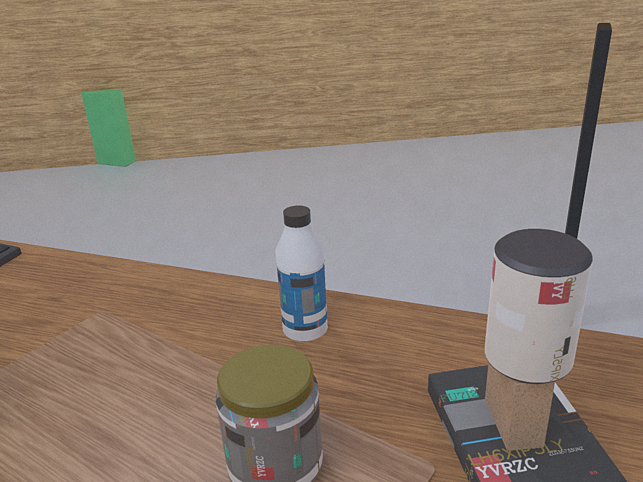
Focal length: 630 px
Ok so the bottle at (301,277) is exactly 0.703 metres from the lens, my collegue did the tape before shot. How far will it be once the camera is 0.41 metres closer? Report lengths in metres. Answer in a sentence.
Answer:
That comes to 0.293 metres.
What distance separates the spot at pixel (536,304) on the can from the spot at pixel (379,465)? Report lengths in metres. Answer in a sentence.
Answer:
I get 0.214 metres.
